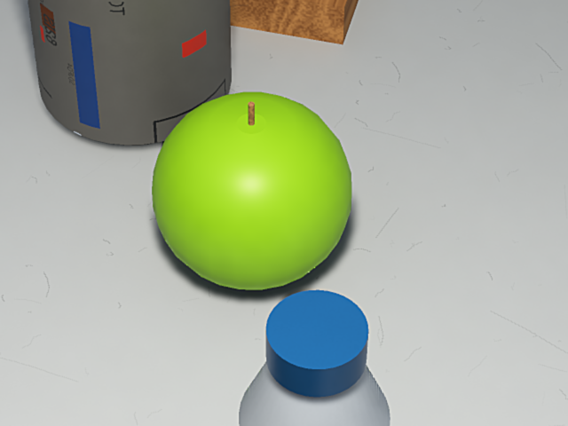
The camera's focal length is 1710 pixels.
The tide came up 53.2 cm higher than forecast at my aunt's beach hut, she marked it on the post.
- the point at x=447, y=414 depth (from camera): 64.8 cm
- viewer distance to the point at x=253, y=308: 68.3 cm
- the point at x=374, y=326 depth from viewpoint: 67.7 cm
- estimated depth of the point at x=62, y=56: 71.3 cm
